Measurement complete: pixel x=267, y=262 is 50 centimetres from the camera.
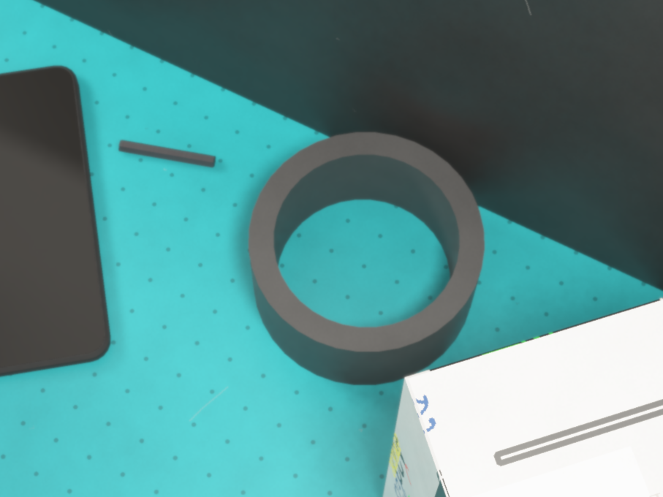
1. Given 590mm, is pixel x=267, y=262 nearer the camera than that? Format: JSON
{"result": true}
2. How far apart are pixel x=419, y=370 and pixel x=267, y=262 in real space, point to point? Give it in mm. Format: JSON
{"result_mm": 70}
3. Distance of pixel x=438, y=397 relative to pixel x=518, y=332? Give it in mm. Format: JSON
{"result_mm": 181}
